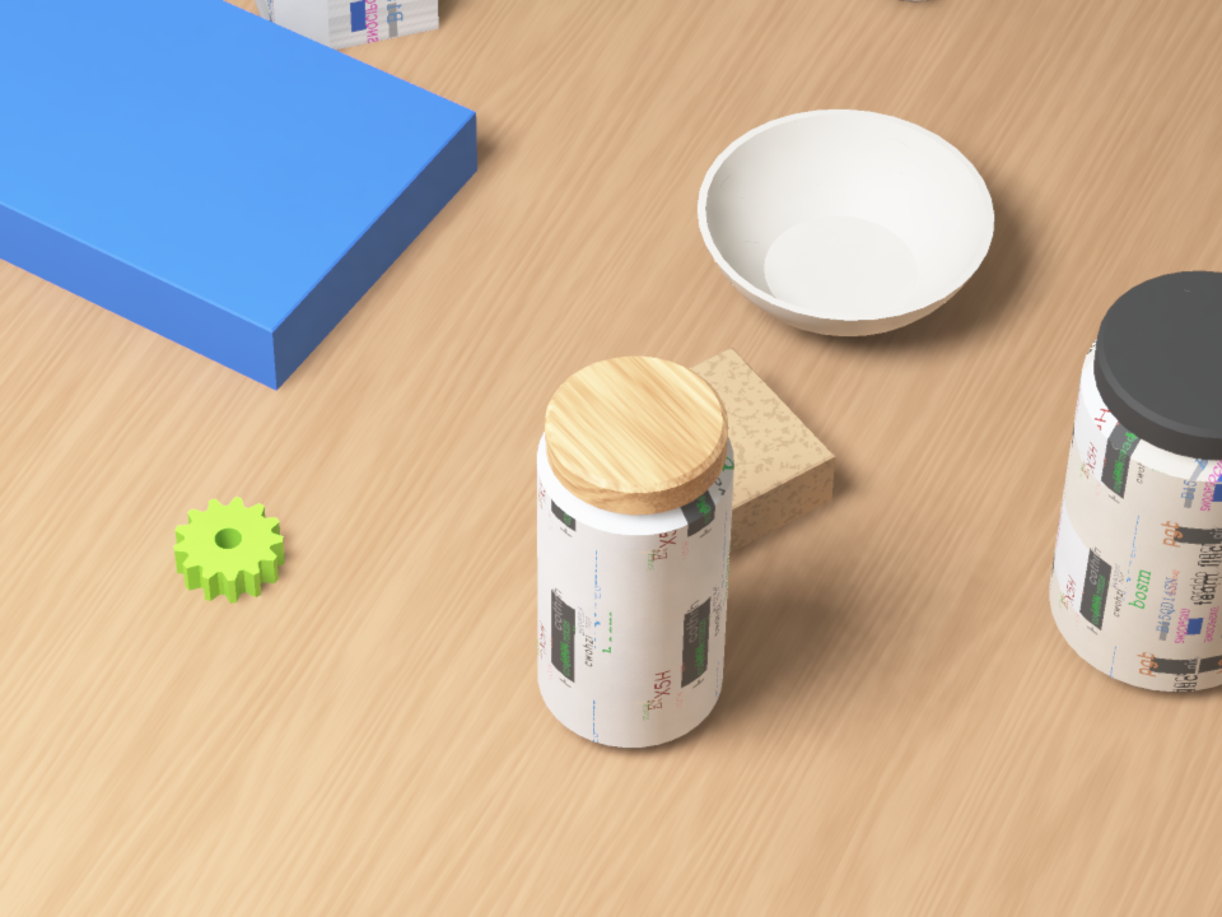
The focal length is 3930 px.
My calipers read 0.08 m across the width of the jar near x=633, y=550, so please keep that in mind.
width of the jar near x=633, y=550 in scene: 0.08 m
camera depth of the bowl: 1.93 m
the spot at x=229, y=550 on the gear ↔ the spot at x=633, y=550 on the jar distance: 0.24 m
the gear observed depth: 1.77 m
